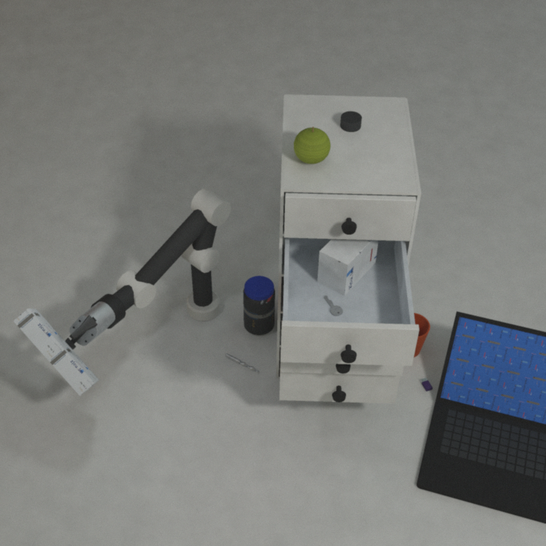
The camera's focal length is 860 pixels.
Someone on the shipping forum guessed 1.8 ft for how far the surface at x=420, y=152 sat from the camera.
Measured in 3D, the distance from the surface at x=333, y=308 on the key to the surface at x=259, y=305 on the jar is 1.1 ft.
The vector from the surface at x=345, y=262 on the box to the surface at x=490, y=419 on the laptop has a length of 1.7 ft.
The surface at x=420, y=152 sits 8.1 ft from the camera.
